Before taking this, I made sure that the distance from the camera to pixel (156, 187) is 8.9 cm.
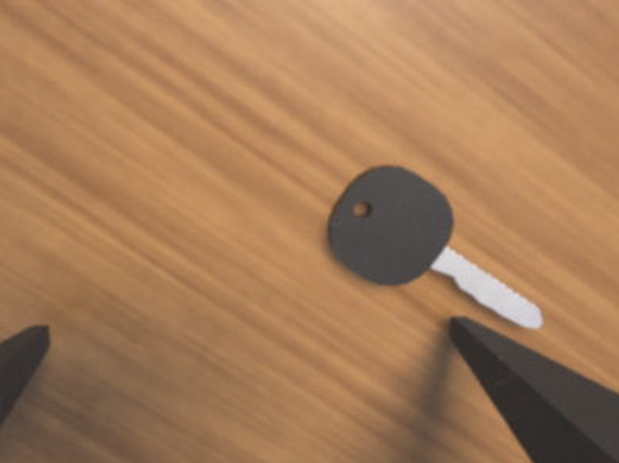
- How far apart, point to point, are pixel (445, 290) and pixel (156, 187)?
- I get 6.1 cm.
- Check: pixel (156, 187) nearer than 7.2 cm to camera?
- No.
